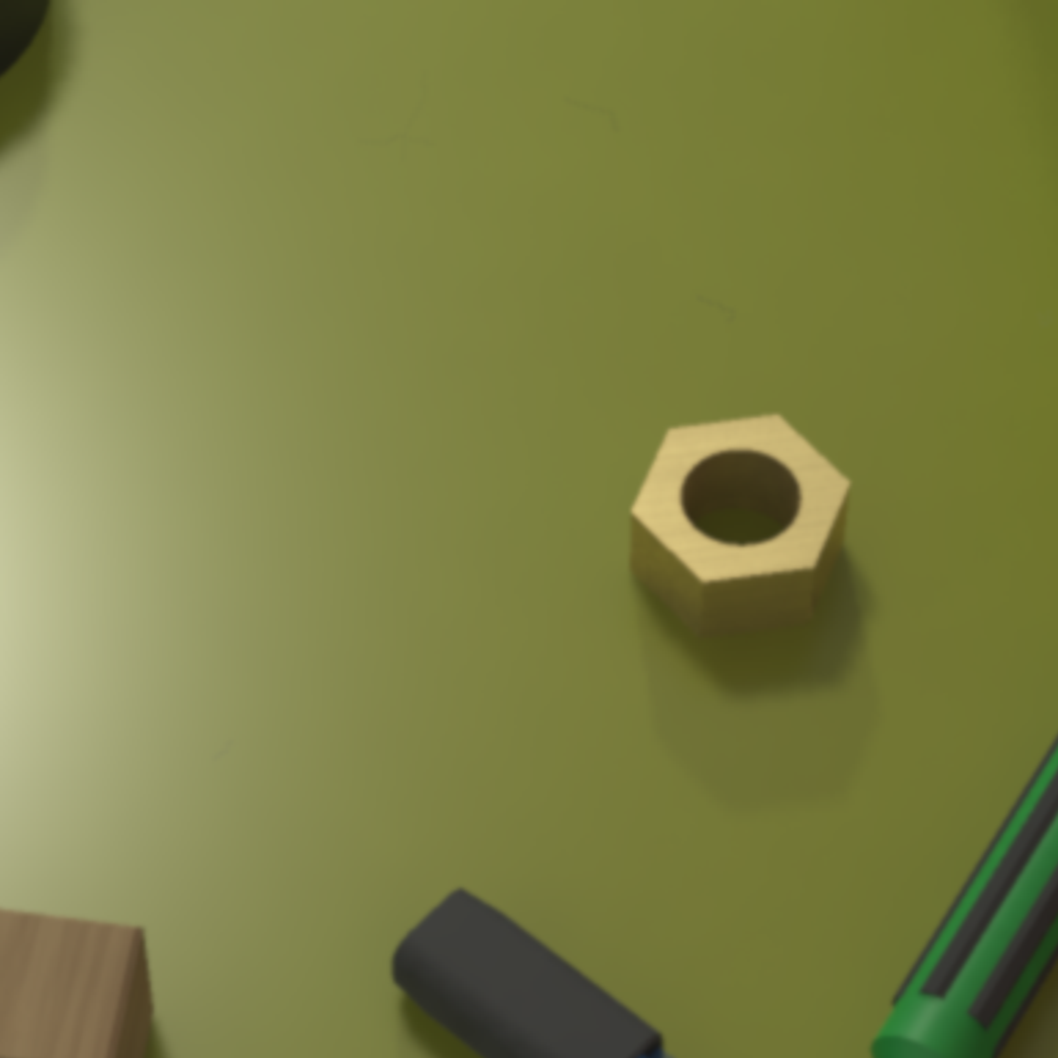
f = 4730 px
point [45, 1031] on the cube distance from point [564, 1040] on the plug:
6.5 cm
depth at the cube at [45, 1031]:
58.7 cm
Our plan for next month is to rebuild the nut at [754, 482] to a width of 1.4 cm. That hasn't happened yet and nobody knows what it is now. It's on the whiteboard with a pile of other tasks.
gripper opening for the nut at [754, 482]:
2.8 cm
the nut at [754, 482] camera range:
64.5 cm
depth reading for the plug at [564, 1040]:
59.4 cm
